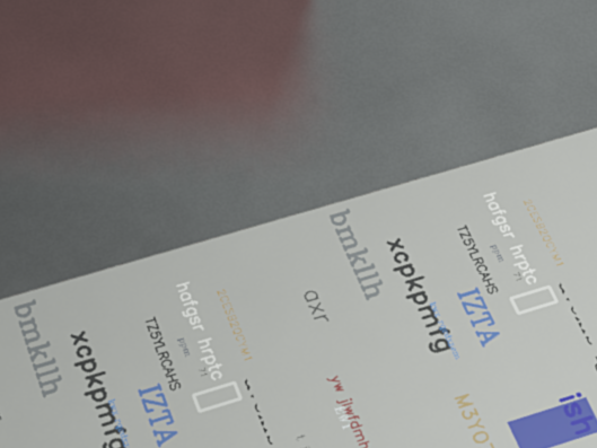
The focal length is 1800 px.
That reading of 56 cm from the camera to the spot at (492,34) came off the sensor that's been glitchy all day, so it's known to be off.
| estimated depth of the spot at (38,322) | 41 cm |
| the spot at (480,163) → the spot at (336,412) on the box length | 8 cm |
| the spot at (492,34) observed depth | 51 cm |
